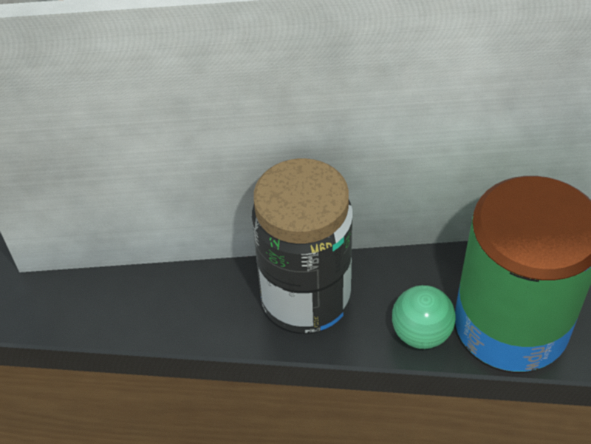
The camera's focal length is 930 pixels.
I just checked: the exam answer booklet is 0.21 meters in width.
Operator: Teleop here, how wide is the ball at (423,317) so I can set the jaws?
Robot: The ball at (423,317): about 0.038 meters.
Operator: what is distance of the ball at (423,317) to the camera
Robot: 0.569 meters from the camera.
